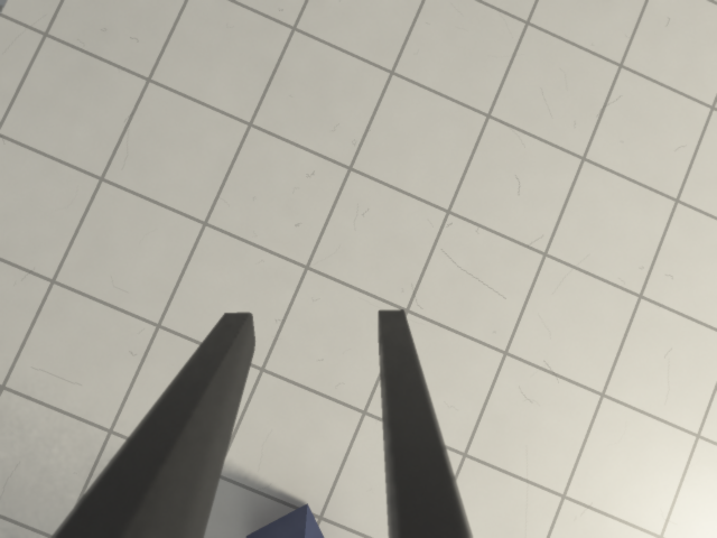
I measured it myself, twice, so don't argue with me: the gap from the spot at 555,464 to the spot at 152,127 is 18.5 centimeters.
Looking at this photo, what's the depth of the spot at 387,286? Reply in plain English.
Relative to the camera, the spot at 387,286 sits at a depth of 18.5 centimeters.
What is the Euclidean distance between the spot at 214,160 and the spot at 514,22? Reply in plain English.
The spot at 214,160 and the spot at 514,22 are 12.1 centimeters apart.
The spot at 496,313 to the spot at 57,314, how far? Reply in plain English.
A straight line from the spot at 496,313 to the spot at 57,314 would be 15.2 centimeters long.
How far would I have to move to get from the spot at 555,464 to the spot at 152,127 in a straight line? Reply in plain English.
From the spot at 555,464 to the spot at 152,127 it is 18.5 centimeters.
